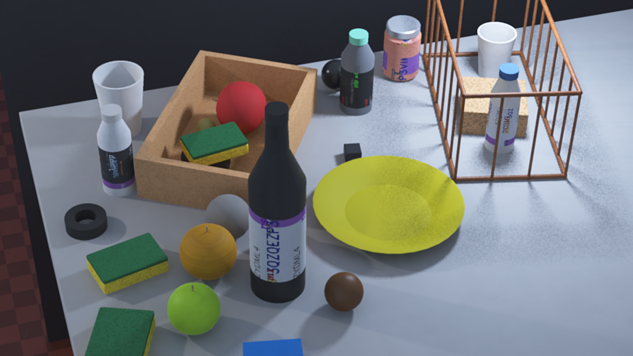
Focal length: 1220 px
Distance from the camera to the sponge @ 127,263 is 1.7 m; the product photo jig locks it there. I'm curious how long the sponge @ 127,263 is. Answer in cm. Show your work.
Distance = 170.0 cm (as stated)
Opposite edges: (93, 276), (162, 249)
Size in the image = sqrt((162 - 93)**2 + (276 - 249)**2) = 74 px
True size = distance * size in the image / focal length = 170.0 * 74 / 1220 = 10.3 cm
